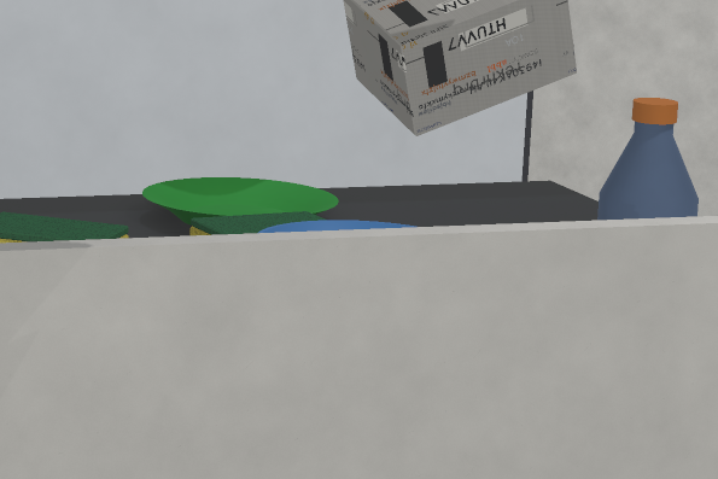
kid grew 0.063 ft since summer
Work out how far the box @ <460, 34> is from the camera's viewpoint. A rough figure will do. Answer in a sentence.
It's roughly 6 ft from the lens.
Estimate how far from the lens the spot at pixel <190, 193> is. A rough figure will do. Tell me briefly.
Maybe 9 ft.
